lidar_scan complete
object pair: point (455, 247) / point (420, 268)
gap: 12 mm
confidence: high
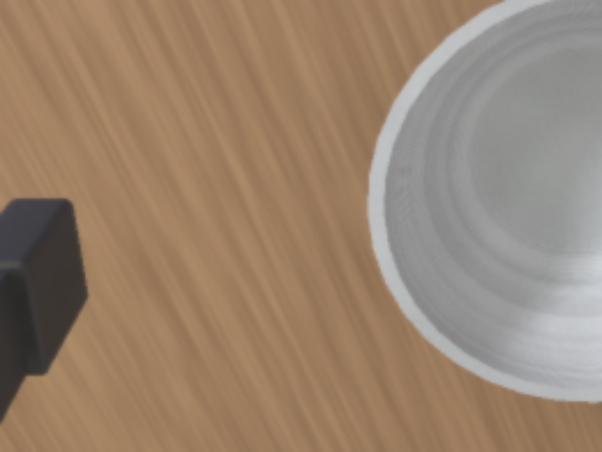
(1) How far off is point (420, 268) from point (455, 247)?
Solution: 12 mm
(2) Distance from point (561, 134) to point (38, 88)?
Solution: approx. 110 mm
